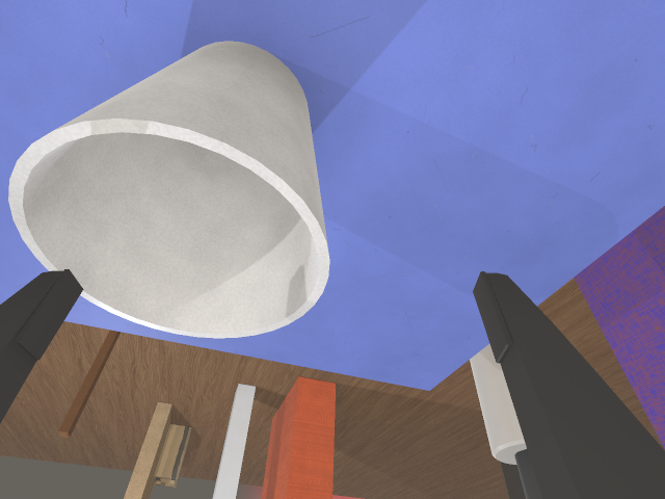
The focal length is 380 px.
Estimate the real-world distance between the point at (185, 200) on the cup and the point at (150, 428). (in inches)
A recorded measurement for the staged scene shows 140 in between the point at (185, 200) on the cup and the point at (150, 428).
140 in
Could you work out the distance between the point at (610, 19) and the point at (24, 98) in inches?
Approximately 12.3 in
